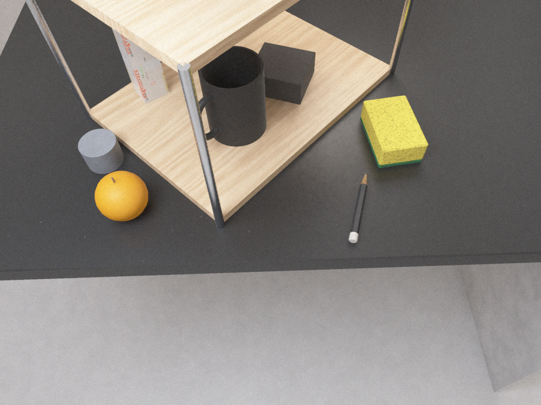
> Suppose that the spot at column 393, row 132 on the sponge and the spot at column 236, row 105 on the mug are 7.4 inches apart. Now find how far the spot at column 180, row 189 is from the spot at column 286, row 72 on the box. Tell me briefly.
Straight line: 8 inches.
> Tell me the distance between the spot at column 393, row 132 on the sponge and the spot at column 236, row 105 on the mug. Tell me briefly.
Based on your figure, 7.4 inches.
